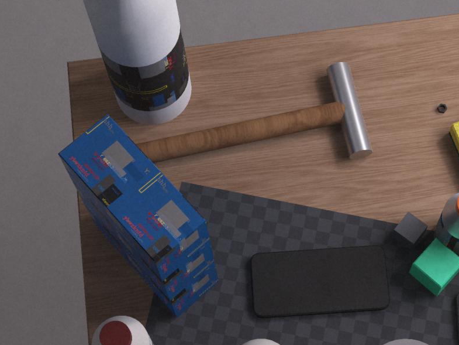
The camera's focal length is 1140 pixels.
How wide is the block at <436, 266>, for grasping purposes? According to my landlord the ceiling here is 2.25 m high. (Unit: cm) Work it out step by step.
Depth ≈ 120.8 cm
Opposite edges: (421, 254), (451, 279)
Apparent span = √((451 − 421)² + (279 − 254)²) = 39 px
True span = depth × apparent span / focal length = 120.8 × 39 / 1140 = 4.1 cm
